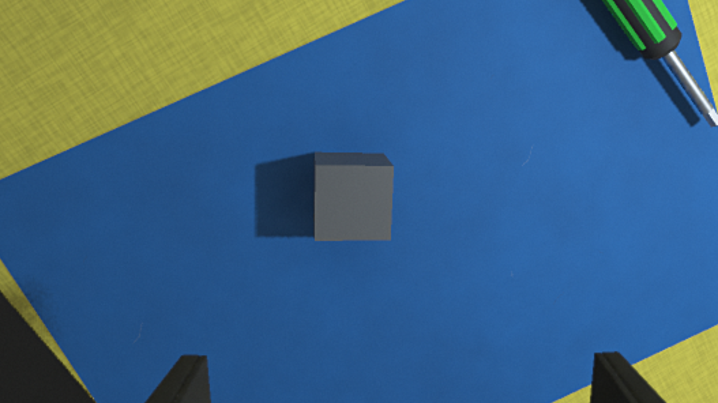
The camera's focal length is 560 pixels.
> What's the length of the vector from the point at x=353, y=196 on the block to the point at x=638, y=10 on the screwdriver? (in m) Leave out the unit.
0.172
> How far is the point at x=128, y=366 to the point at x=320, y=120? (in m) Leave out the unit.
0.175
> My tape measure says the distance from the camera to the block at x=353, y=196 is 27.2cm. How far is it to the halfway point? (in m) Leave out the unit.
0.136
